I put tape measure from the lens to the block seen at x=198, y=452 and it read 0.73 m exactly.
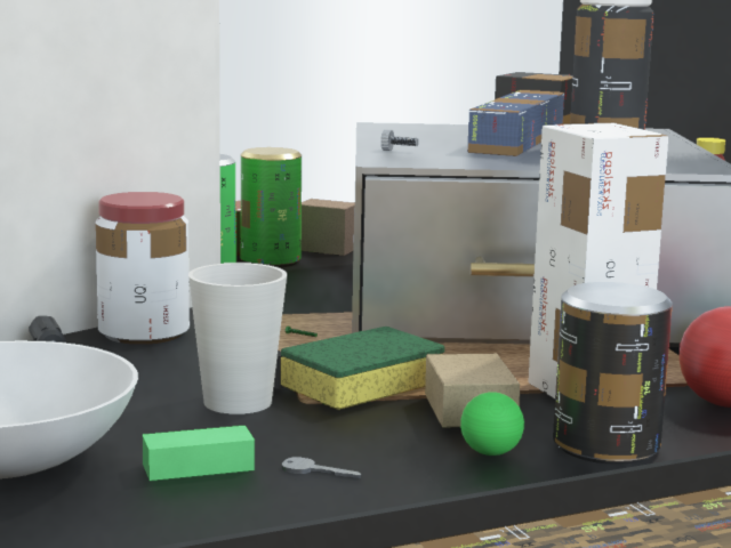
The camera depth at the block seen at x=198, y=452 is 0.73 m.
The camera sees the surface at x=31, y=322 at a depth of 0.97 m.
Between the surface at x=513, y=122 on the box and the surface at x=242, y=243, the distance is 0.32 m.
